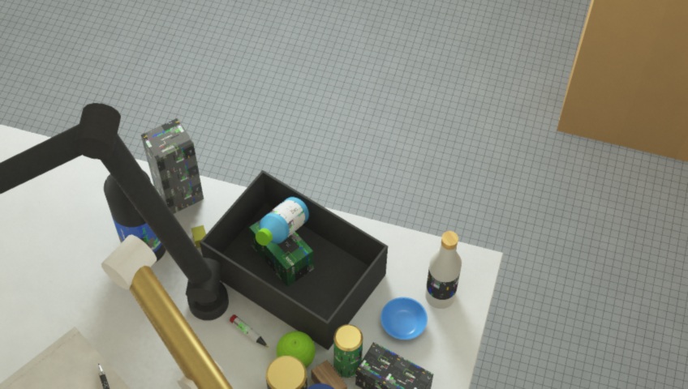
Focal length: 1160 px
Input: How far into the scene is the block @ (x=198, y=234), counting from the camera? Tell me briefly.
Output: 7.6 feet, roughly.
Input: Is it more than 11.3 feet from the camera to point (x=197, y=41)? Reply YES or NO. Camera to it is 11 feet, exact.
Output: NO.
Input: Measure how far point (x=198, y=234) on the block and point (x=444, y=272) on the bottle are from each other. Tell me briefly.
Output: Straight line: 1.6 feet.
